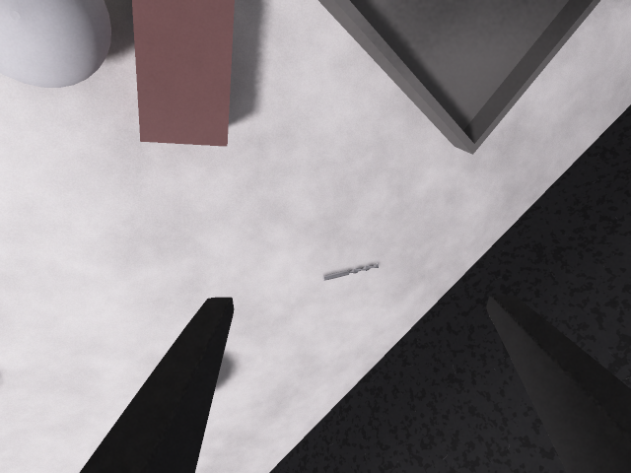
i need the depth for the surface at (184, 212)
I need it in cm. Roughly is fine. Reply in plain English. 25 centimetres from the camera.
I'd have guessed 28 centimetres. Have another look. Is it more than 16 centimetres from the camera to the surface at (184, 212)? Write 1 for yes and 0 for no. 1
